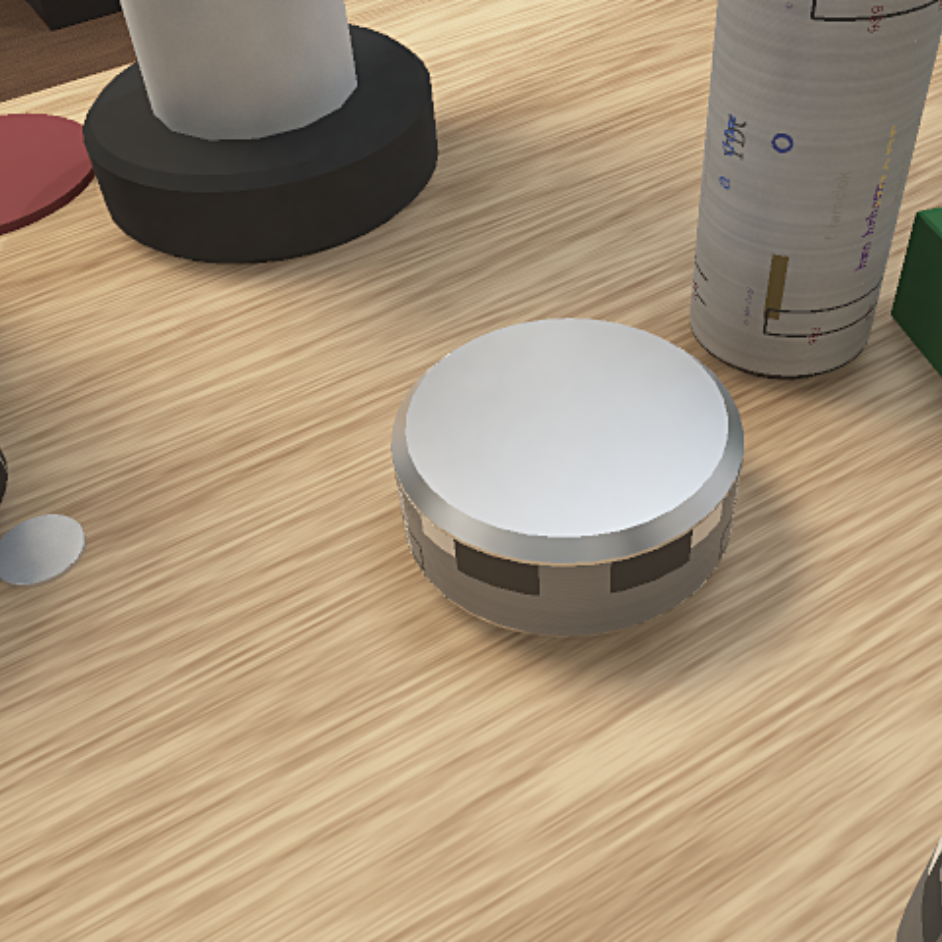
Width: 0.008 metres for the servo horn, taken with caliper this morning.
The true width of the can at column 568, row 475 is 0.079 metres.
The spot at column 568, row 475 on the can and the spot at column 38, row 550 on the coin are 0.144 metres apart.
